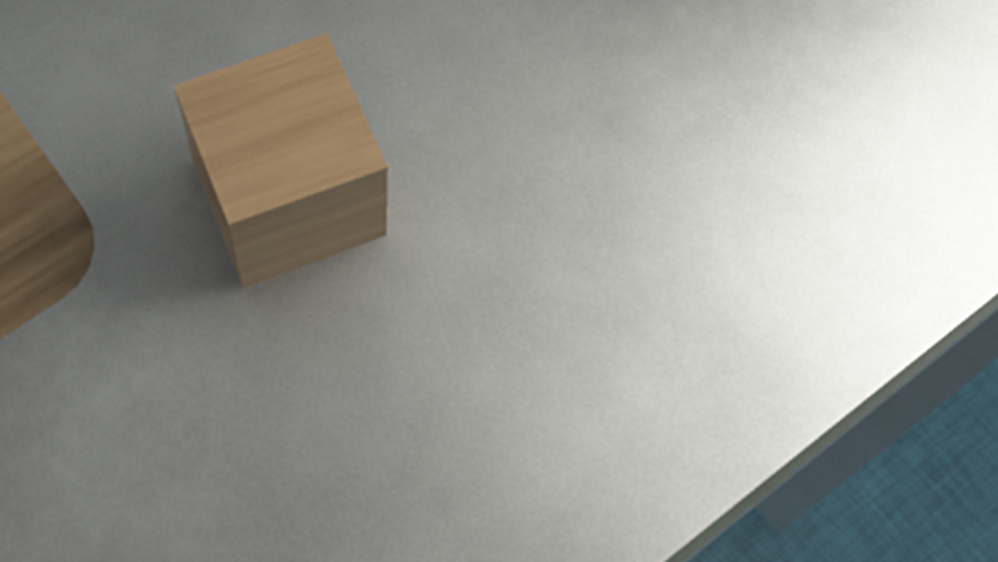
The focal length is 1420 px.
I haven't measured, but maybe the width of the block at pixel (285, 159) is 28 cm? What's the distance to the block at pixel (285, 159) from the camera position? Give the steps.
Physical size ≈ 3.2 cm
Edge pixels: (204, 188), (369, 127)
Size in the image = √((369 - 204)² + (188 - 127)²) = 176 px
Distance = focal length × physical size / size in the image = 1420 × 3.2 / 176 = 25.8 cm
